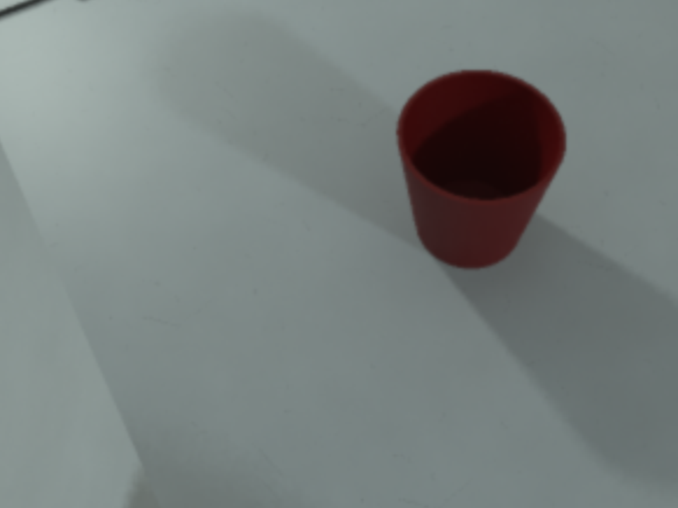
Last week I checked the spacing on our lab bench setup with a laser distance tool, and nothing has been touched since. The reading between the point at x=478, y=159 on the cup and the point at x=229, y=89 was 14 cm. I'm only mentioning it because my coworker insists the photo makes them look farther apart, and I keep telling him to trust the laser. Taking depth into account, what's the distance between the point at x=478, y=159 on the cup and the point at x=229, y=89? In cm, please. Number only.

14

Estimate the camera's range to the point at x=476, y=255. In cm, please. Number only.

52.2

